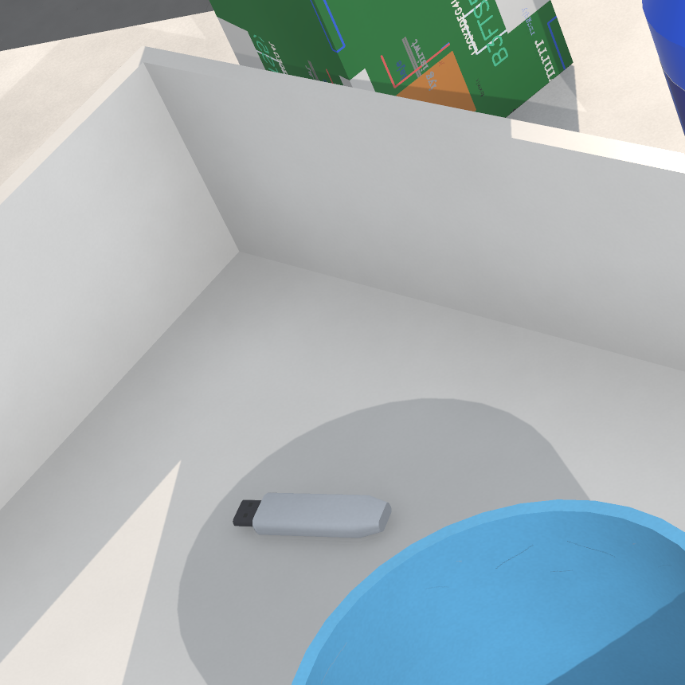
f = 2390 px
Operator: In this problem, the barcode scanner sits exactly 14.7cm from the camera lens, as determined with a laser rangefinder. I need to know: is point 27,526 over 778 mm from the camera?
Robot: No.
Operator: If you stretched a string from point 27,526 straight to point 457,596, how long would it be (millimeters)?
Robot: 200 mm.
